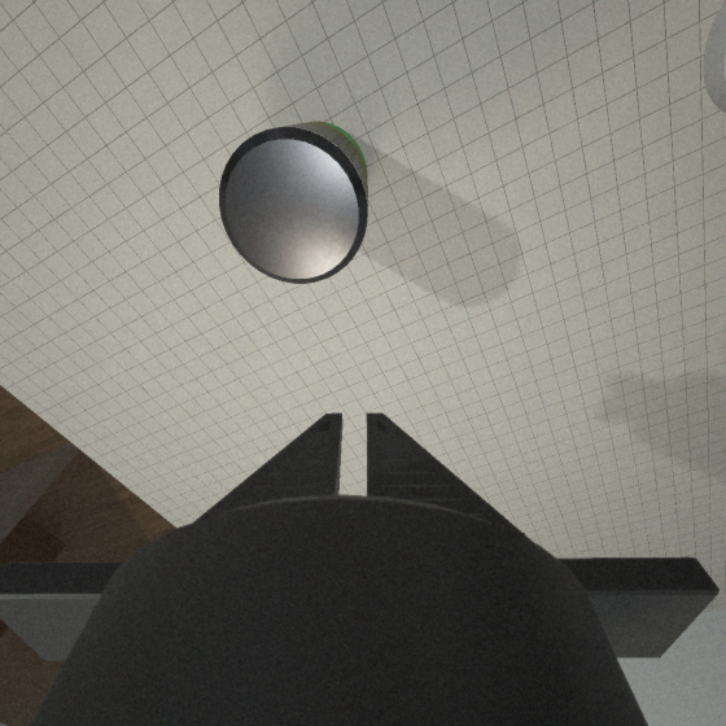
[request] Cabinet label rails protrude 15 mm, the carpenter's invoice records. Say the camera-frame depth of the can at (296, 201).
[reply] 166 mm
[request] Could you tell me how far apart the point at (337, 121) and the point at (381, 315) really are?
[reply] 144 mm
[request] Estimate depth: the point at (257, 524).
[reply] 41 mm
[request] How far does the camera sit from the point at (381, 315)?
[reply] 330 mm
